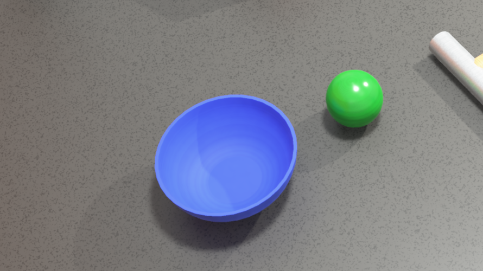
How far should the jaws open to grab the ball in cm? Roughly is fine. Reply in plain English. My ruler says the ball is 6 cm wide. 6 cm
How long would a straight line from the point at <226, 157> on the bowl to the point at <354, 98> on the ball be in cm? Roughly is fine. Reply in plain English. I get 15 cm.
